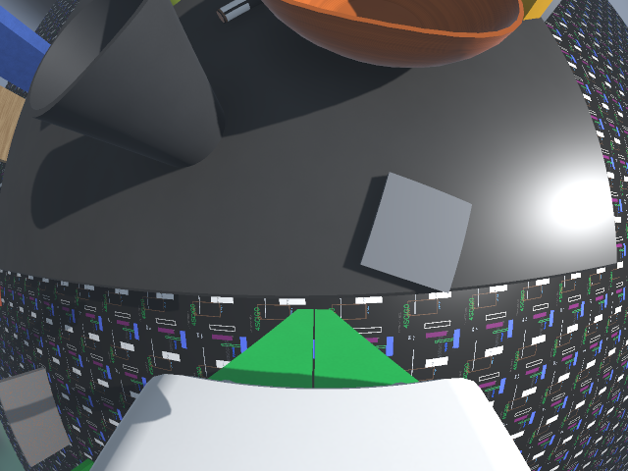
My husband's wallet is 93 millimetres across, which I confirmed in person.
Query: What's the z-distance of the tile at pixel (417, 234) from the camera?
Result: About 130 millimetres.
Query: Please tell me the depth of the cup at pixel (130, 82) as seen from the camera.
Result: About 64 millimetres.
